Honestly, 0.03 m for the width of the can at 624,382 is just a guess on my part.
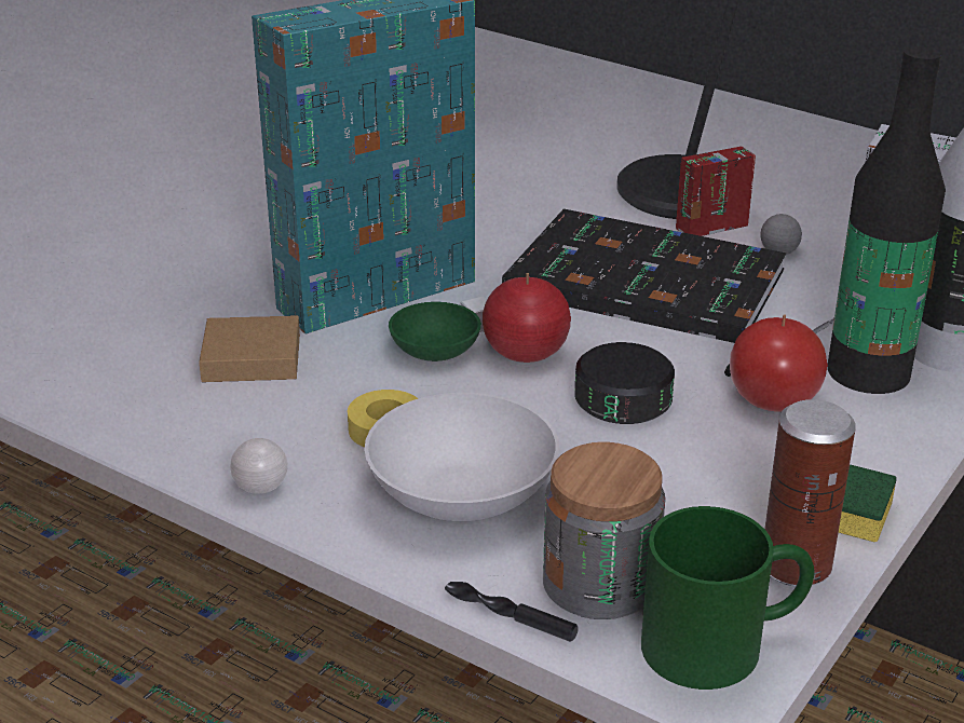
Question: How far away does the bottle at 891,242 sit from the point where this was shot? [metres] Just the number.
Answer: 1.21

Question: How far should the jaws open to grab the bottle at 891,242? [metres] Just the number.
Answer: 0.07

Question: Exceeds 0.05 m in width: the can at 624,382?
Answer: yes

